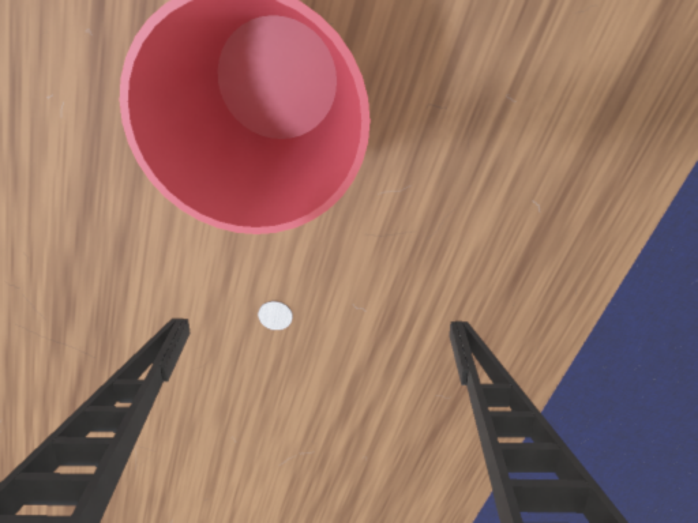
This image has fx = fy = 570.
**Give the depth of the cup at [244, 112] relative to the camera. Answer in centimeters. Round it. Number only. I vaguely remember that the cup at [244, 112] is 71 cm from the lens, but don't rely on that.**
28

